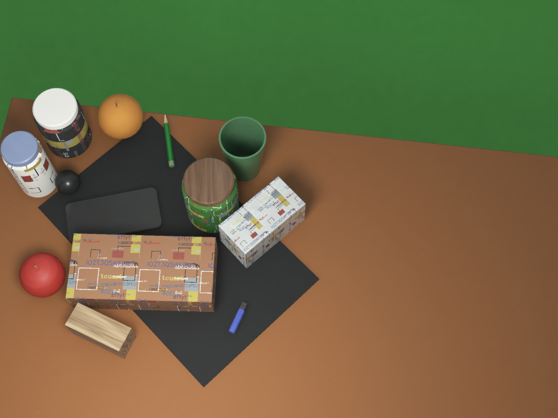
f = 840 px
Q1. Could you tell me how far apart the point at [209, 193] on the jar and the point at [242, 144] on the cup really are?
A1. Going straight from the point at [209, 193] on the jar to the point at [242, 144] on the cup covers 0.17 metres.

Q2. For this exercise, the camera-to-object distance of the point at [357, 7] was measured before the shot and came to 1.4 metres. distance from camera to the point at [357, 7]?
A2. In camera coordinates, the point at [357, 7] has a depth of 1.4 metres.

